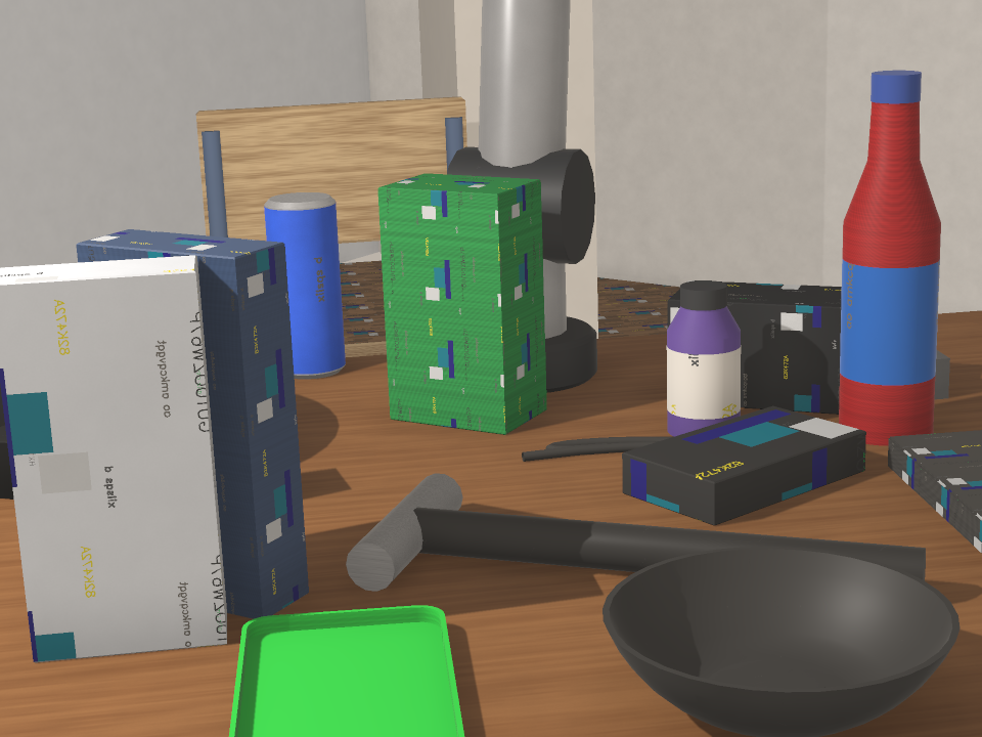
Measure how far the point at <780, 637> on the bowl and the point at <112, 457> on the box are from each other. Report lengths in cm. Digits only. 32.1
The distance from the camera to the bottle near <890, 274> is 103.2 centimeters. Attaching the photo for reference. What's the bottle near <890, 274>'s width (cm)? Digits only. 5.8
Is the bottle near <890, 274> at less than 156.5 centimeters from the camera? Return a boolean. True
